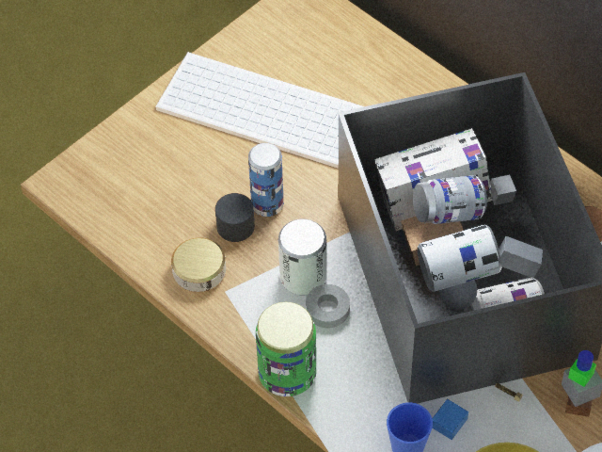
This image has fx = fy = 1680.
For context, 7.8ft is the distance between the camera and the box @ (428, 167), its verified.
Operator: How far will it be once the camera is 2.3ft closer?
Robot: It works out to 5.5ft.
